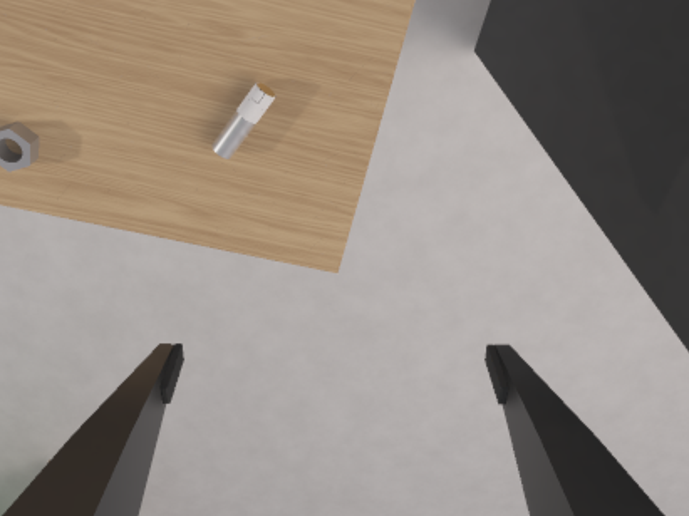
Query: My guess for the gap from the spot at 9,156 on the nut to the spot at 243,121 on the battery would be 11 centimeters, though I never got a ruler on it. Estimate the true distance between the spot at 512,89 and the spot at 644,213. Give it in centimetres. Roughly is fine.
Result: About 47 centimeters.
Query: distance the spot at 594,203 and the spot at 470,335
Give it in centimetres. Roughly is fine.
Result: Straight line: 101 centimeters.
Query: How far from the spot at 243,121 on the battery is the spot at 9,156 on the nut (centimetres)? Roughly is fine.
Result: roughly 15 centimeters
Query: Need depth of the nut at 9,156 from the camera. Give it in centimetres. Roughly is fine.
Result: The camera is 40 centimeters from the nut at 9,156.
